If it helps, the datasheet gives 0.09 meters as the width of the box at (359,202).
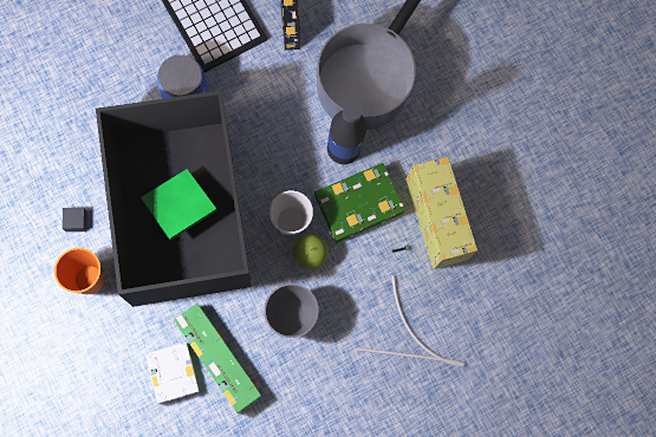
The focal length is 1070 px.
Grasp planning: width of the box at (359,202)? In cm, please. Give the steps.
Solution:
Actual size = 9.0 cm (your figure)
So the width is 9.0 cm.
